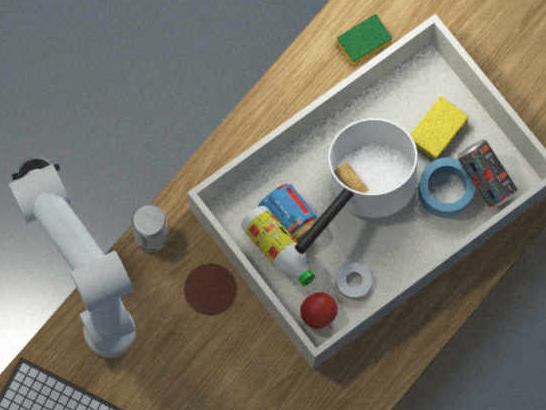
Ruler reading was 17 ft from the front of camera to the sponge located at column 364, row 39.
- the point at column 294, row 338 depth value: 16 ft
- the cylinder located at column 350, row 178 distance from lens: 17 ft
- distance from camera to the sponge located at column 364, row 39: 17 ft
